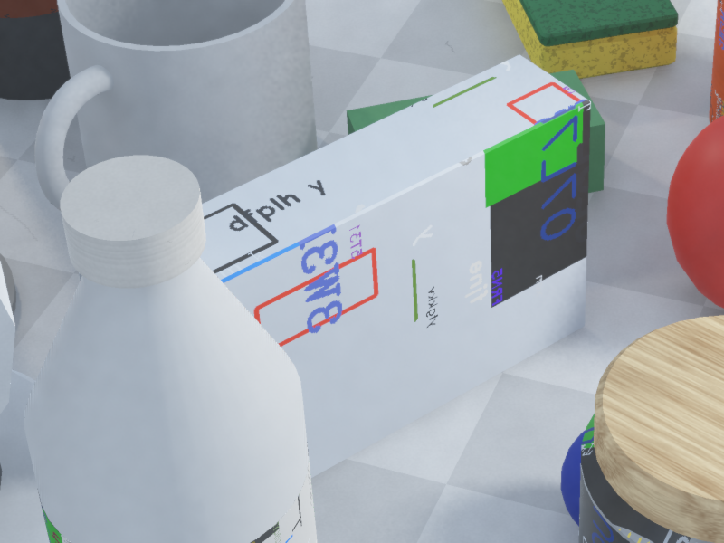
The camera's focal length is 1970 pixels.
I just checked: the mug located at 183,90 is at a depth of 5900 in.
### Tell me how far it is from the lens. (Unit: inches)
I think there's been a mix-up: it looks like 27.3 in, not 5900 in.

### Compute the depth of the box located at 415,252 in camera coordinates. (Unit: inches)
roughly 23.9 in

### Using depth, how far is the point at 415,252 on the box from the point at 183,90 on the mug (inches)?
roughly 5.1 in

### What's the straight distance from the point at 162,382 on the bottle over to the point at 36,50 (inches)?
roughly 15.5 in

